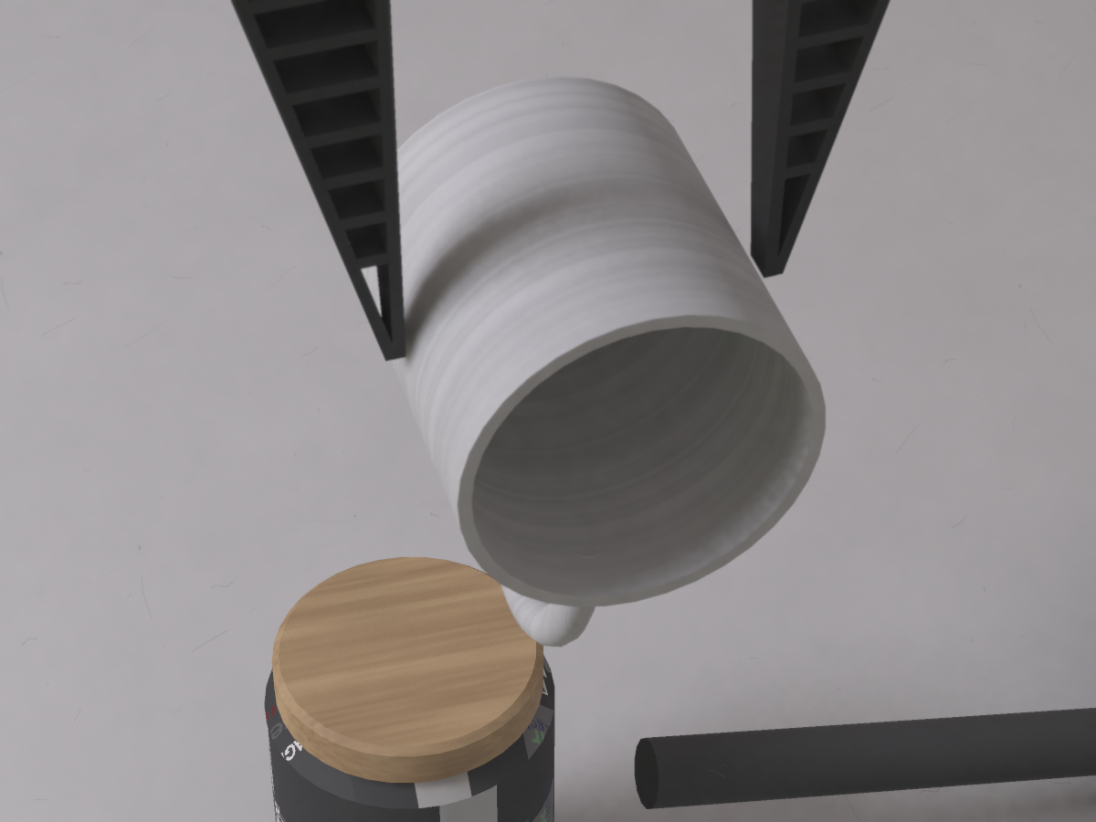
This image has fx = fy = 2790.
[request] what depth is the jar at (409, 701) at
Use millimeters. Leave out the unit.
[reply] 776
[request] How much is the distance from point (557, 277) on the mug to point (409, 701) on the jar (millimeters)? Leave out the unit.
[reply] 248
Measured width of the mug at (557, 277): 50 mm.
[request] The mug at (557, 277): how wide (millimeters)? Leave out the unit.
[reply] 50
